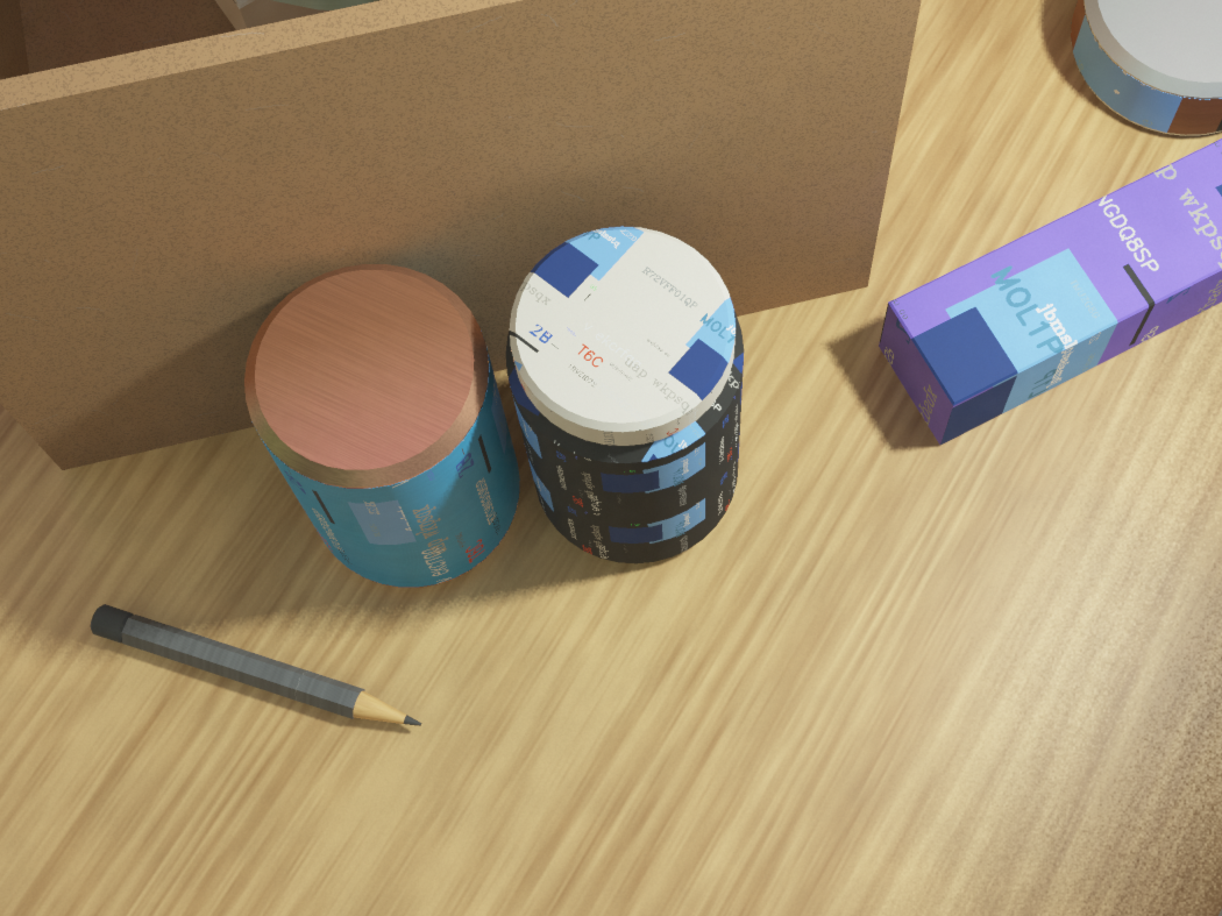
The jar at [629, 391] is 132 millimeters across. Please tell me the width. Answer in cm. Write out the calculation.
Real size = 13.2 cm, as given
Answer: 13.2 cm
